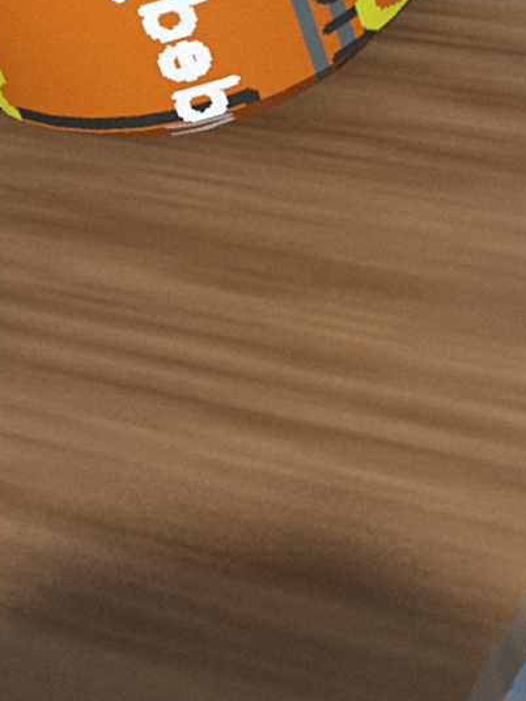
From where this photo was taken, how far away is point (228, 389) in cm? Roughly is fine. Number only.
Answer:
28
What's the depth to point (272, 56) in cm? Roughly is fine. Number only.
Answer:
30
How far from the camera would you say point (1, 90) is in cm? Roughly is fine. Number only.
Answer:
31
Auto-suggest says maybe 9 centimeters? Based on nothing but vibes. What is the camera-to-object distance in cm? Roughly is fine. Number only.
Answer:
31
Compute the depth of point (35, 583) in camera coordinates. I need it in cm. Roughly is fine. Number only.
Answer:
26
